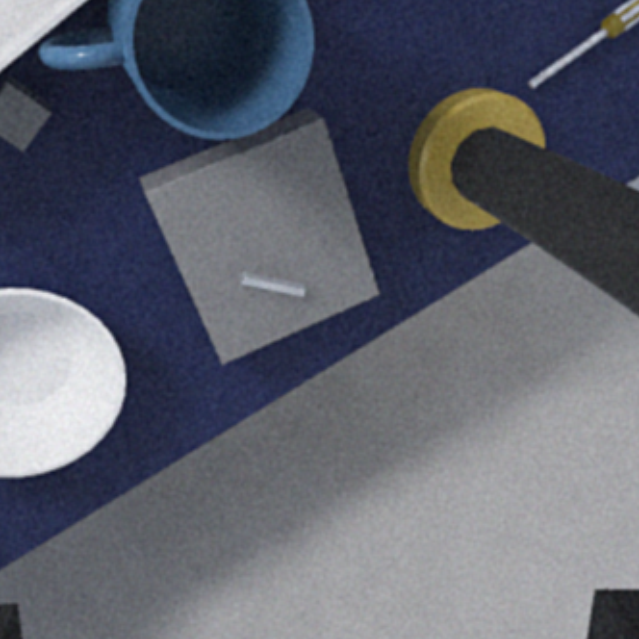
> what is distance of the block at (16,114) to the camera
41.5 cm
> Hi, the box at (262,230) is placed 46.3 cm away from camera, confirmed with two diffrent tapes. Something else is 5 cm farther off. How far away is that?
51.3 cm
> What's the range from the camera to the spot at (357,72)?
47.2 cm
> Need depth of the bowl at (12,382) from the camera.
48.5 cm
